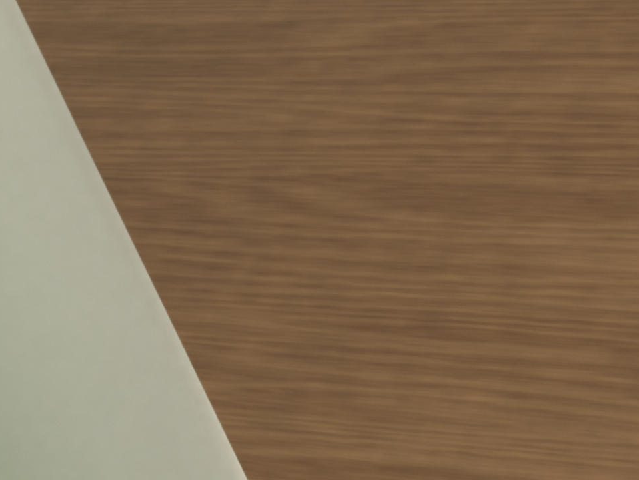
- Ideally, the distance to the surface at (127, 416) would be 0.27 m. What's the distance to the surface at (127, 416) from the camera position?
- 0.354 m
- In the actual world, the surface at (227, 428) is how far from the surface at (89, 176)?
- 1.809 m
